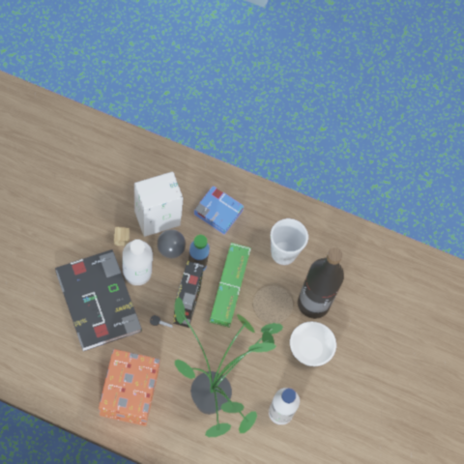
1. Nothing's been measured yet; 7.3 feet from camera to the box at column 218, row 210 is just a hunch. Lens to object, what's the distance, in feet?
8.7
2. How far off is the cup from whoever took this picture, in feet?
8.6
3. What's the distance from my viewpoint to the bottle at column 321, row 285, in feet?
7.8
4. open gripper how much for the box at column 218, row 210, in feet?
0.3
